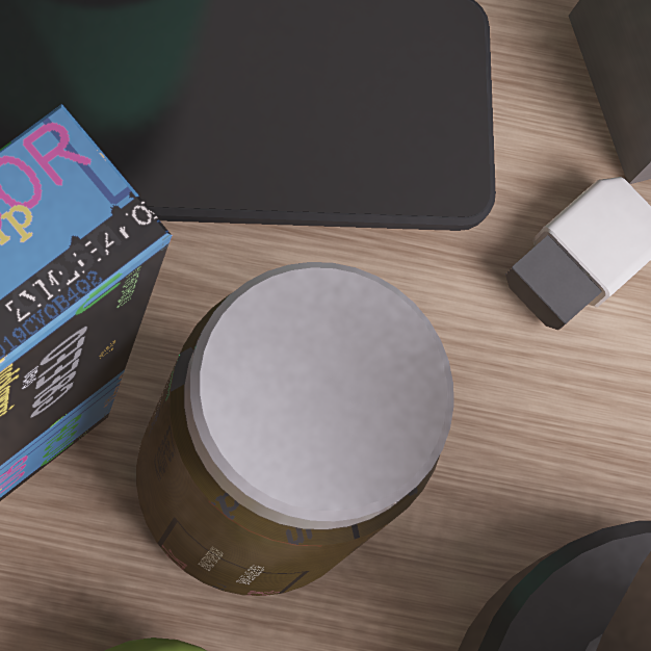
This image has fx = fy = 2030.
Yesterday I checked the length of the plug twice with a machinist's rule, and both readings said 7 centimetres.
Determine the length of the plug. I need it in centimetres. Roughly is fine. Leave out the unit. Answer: 7
